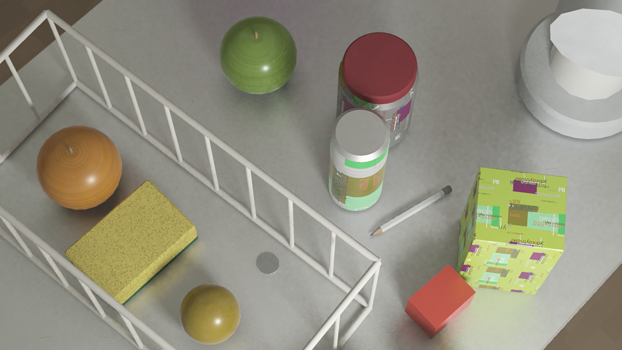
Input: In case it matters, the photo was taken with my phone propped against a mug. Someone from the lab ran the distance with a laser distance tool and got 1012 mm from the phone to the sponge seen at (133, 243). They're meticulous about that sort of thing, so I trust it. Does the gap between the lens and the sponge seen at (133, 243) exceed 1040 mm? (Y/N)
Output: N
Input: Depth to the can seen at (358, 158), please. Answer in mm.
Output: 943 mm
